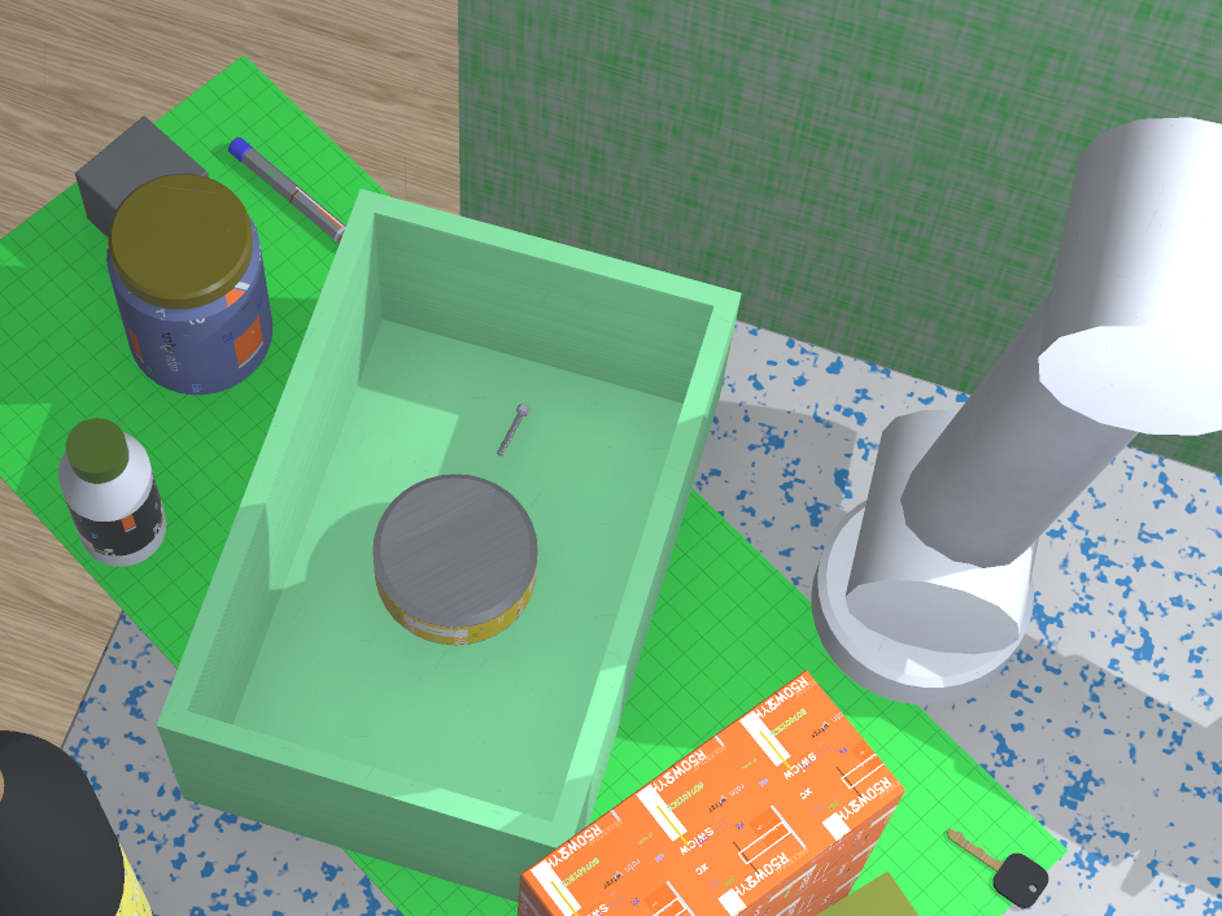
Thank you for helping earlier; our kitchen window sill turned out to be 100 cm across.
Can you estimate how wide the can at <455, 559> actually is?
Looks like 8.3 cm.
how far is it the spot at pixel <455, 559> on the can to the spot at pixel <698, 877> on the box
Estimated: 28.9 cm.
